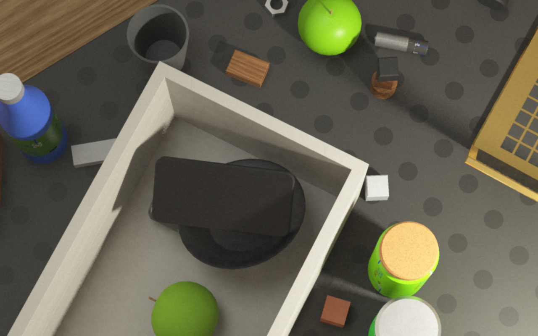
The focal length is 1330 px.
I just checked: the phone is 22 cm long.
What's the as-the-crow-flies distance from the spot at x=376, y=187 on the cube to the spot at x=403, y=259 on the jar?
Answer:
23 cm
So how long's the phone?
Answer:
The answer is 22 cm.
